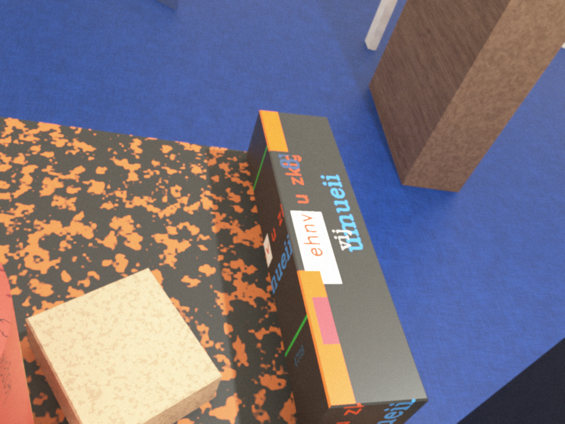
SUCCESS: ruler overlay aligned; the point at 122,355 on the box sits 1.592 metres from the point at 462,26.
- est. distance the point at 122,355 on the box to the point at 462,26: 1.592 metres.
